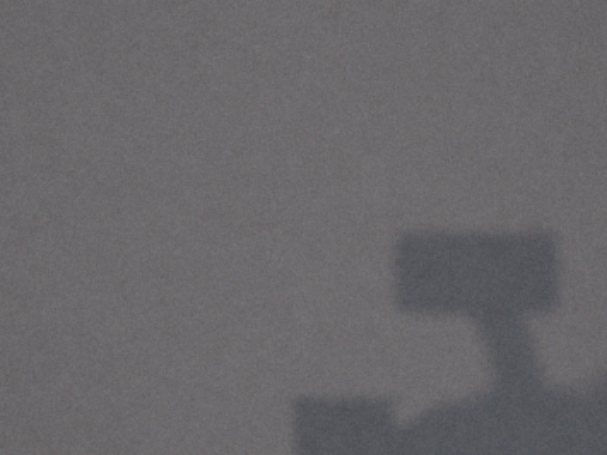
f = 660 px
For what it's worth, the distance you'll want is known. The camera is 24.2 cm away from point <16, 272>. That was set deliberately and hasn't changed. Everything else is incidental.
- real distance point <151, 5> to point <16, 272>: 10.5 cm.
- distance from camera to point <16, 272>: 24.2 cm.
